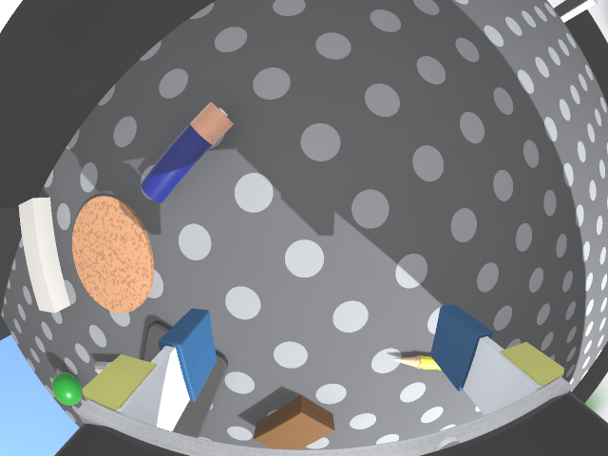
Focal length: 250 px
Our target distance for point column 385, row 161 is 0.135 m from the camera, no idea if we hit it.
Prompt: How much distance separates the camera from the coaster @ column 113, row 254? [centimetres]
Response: about 15.7 cm

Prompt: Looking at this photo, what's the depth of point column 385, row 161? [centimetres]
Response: about 15.4 cm

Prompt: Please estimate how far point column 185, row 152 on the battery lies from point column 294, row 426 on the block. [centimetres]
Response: about 21.3 cm

